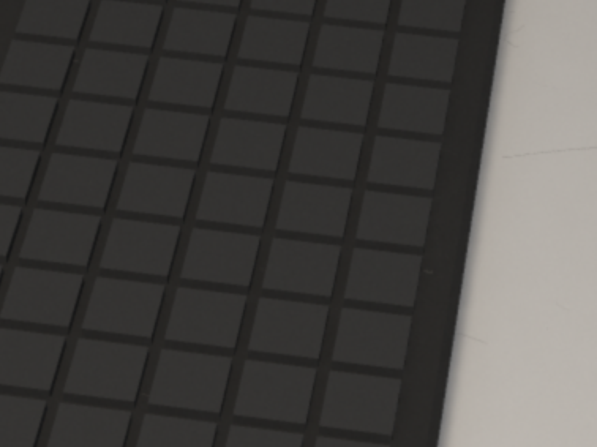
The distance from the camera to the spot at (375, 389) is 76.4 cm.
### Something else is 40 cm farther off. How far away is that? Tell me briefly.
That comes to 116.4 cm.

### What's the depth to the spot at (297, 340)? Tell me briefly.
77.7 cm.

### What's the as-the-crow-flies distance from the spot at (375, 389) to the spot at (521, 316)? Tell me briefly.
Straight line: 7.6 cm.

